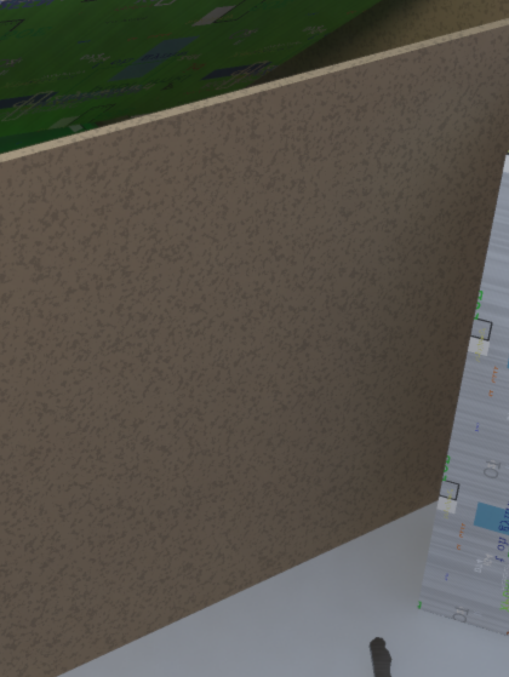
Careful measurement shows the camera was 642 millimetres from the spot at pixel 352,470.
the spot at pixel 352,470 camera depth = 642 millimetres
